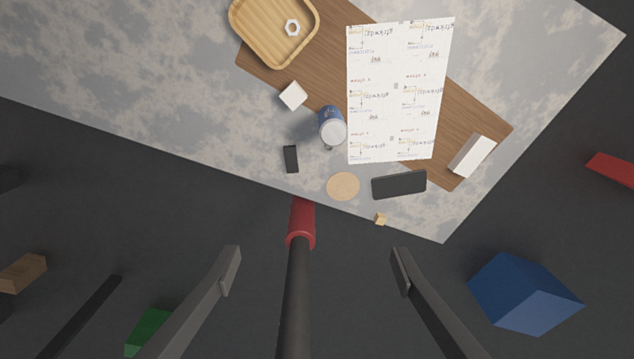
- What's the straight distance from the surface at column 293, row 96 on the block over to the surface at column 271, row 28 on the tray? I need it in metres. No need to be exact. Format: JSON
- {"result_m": 0.13}
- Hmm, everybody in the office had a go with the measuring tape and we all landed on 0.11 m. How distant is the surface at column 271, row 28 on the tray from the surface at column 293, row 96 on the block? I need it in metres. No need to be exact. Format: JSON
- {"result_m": 0.11}
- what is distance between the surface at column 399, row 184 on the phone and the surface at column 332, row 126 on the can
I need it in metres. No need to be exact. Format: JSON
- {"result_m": 0.25}
